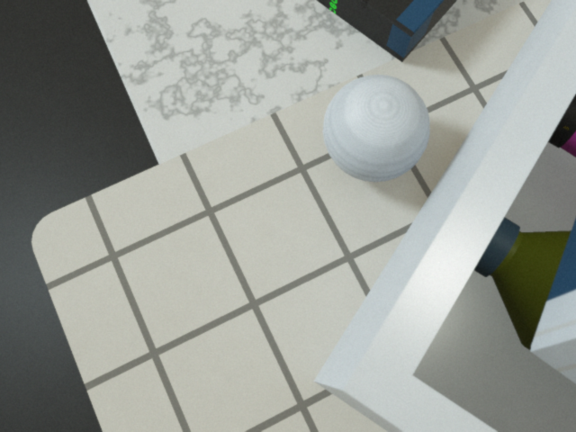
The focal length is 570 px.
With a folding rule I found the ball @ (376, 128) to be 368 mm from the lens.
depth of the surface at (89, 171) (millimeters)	1658
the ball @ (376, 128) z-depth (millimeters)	368
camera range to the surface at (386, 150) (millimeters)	373
